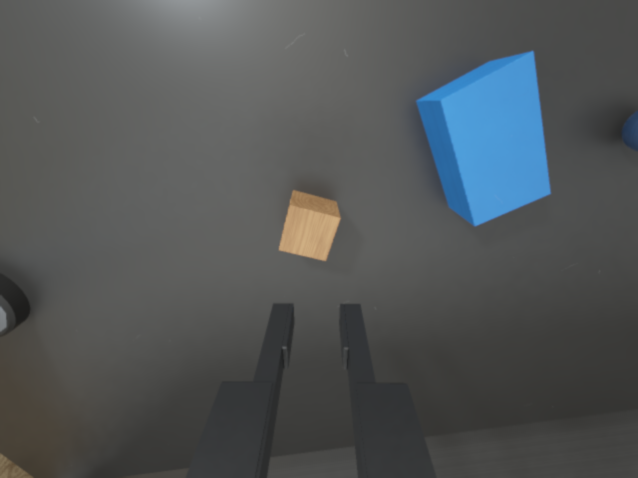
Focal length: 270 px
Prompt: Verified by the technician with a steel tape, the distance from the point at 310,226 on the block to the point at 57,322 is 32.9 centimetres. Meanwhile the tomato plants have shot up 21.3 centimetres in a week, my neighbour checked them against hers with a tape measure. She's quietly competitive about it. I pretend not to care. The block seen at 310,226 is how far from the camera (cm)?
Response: Approx. 22 cm.

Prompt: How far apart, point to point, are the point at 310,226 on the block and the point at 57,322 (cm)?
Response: 32.9 cm.

